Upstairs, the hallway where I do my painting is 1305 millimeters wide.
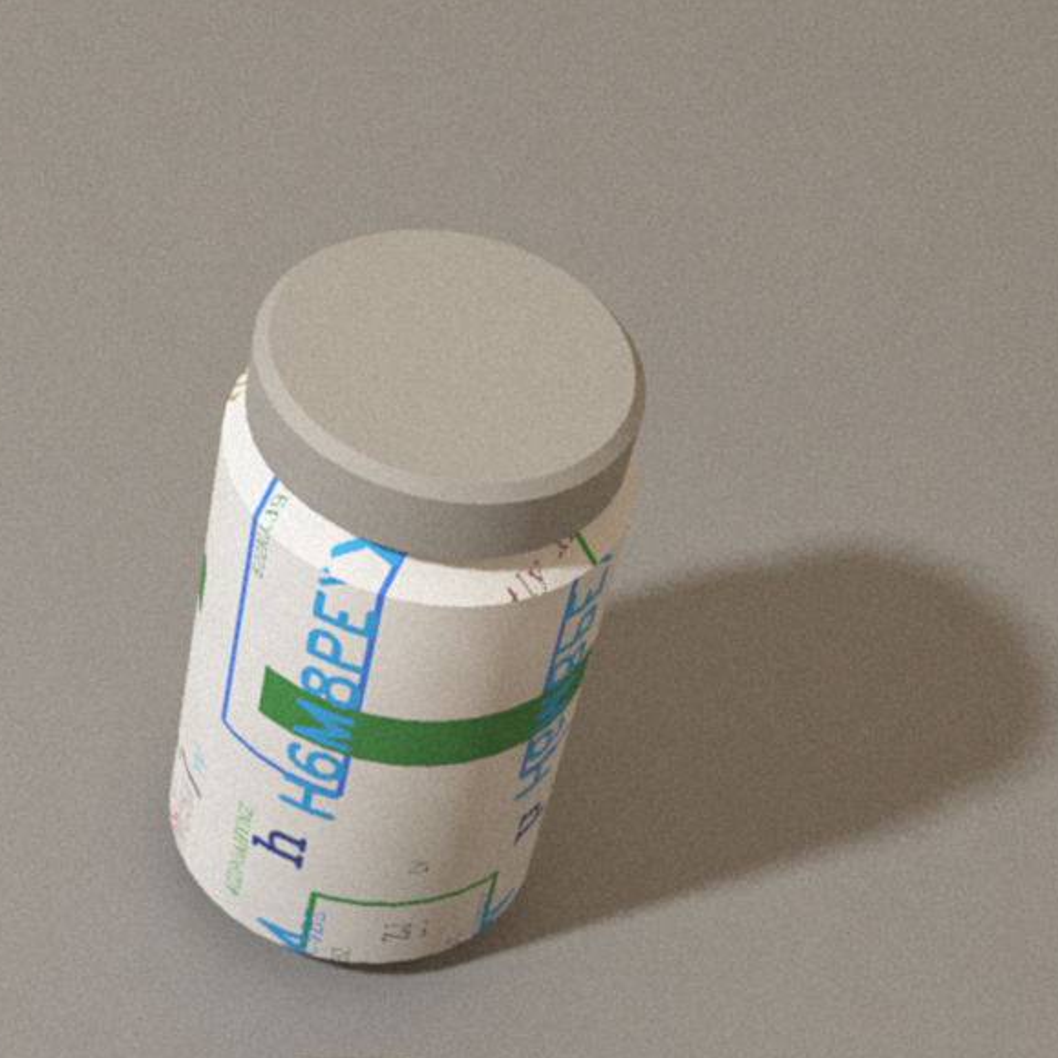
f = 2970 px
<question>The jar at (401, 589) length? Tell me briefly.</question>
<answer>It measures roughly 119 millimeters.</answer>
